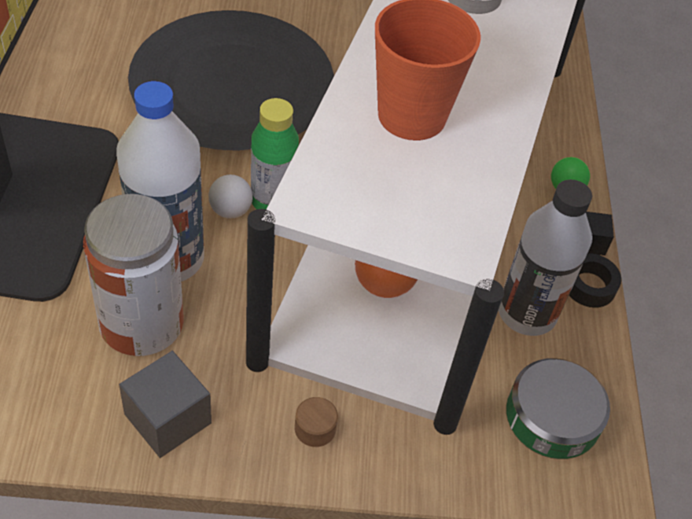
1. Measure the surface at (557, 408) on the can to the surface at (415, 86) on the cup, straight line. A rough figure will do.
31 cm
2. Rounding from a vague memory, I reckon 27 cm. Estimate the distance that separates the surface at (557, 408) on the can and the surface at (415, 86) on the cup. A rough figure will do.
31 cm
